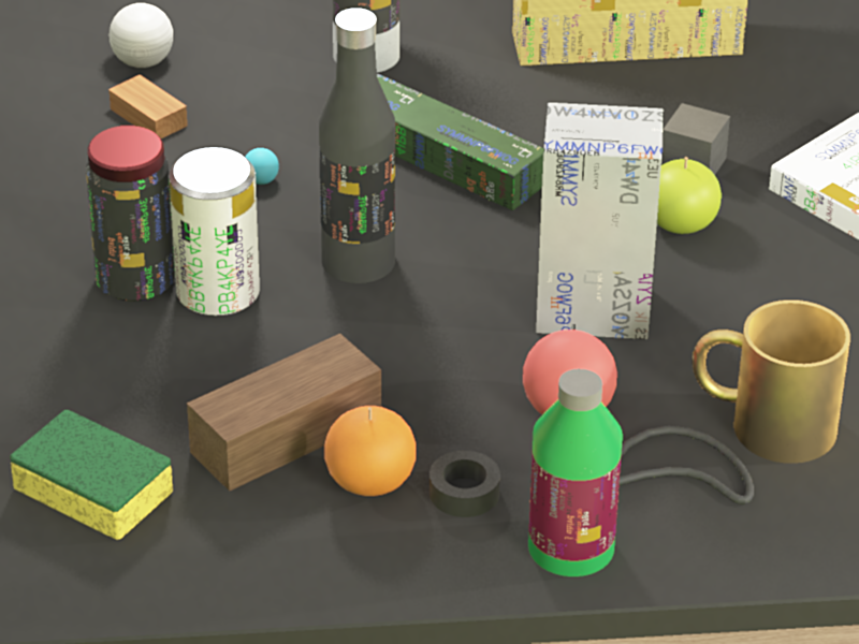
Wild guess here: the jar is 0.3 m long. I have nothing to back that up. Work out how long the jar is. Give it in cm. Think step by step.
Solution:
Depth ≈ 209.9 cm
Edge pixels: (123, 126), (138, 301)
Apparent size = √((138 − 123)² + (301 − 126)²) = 176 px
Focal length ≈ 2670 px
Real size = depth × apparent size / focal length = 209.9 × 176 / 2670 = 13.8 cm
